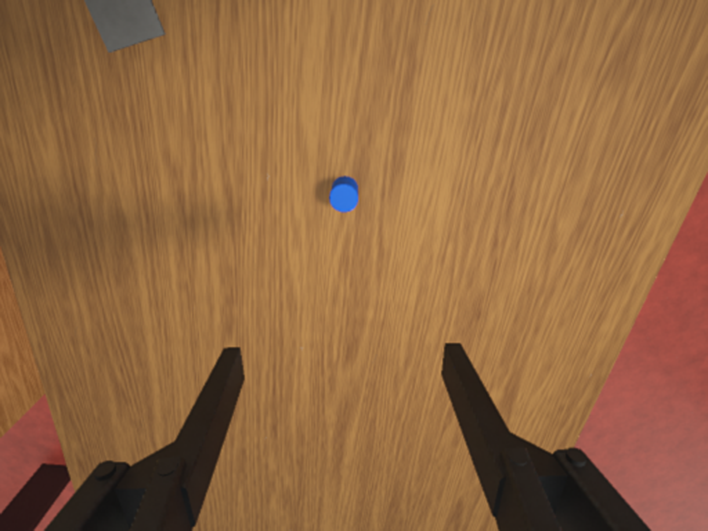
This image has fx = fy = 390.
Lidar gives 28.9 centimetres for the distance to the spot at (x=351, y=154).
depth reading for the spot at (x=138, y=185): 30.1 centimetres.
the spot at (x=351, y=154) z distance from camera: 28.9 centimetres.
